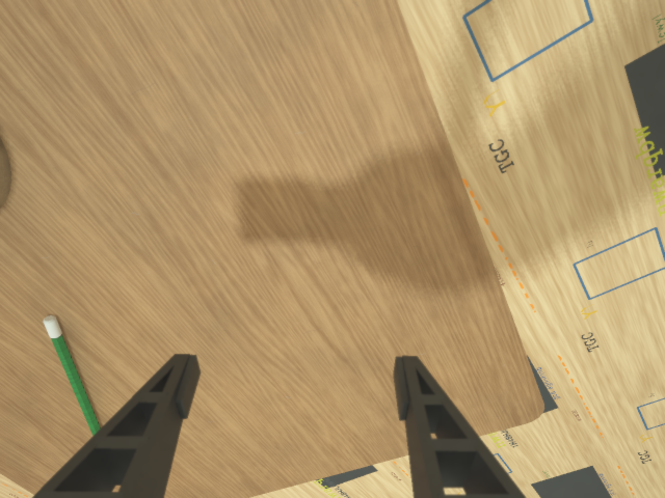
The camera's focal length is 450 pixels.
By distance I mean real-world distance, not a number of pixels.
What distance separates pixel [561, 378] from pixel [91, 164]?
about 322 mm

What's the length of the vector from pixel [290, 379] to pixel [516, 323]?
about 156 mm

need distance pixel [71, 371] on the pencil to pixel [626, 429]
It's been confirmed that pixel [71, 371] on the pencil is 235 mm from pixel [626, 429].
235 mm

